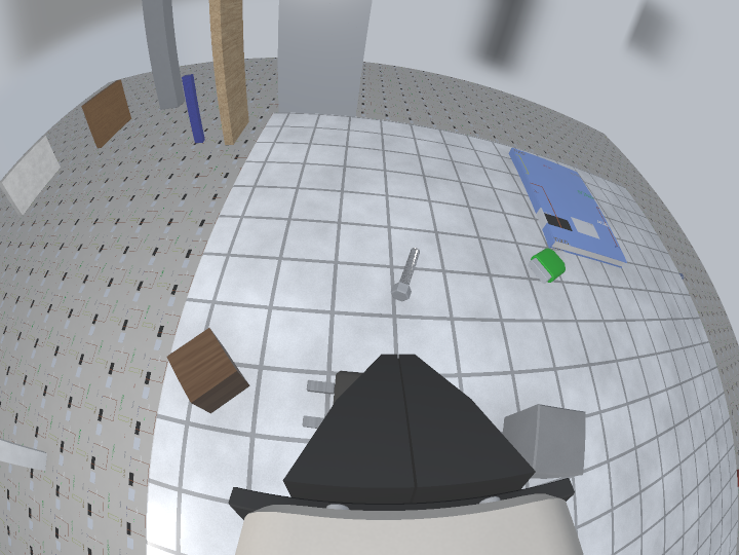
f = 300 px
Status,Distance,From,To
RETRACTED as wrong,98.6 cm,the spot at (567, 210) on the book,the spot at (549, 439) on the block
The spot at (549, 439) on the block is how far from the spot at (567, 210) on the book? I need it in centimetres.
About 29.6 cm.
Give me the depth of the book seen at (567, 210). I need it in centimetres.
About 31.8 cm.
